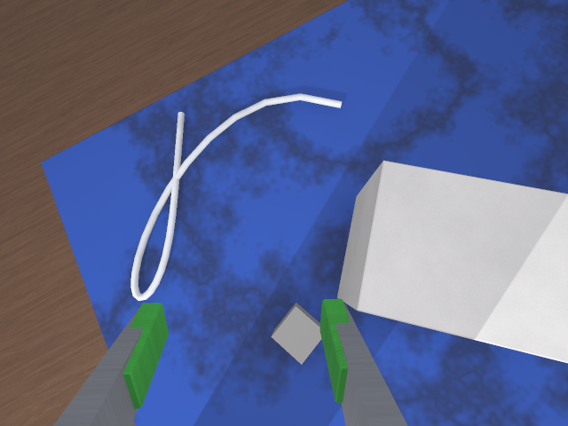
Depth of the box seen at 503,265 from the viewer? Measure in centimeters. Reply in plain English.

Its depth is about 18 centimeters.

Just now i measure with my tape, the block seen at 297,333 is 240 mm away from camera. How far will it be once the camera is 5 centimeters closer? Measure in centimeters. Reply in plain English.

Going by the figure you gave, it's 19 centimeters.

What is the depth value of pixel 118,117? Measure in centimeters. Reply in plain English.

That's 117.9 centimeters.

